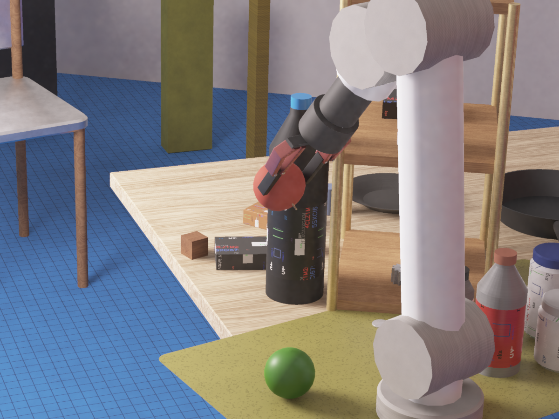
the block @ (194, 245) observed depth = 229 centimetres.
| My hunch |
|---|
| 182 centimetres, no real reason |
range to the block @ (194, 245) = 229 centimetres.
